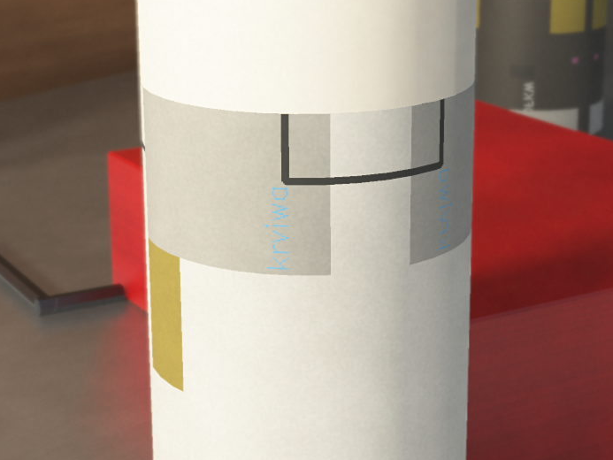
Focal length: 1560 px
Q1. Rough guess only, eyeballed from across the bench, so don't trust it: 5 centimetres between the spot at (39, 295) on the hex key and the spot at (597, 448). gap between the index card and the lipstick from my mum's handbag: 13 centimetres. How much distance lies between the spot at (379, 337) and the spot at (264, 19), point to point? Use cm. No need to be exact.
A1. 7 centimetres or so.

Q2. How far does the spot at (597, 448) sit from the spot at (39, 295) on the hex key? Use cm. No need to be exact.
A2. roughly 21 centimetres

